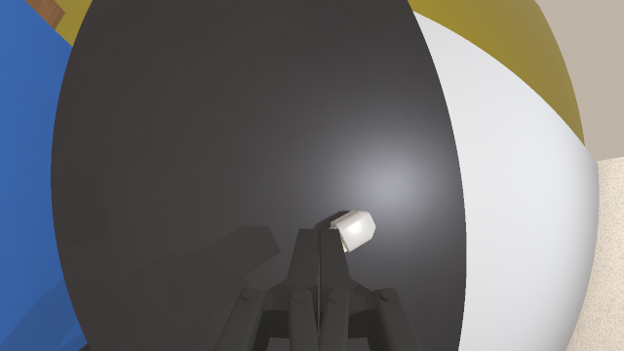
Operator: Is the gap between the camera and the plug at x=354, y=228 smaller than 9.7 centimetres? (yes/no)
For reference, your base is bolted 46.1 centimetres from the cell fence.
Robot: No
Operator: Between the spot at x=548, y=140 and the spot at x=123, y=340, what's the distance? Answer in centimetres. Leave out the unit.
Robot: 55.6
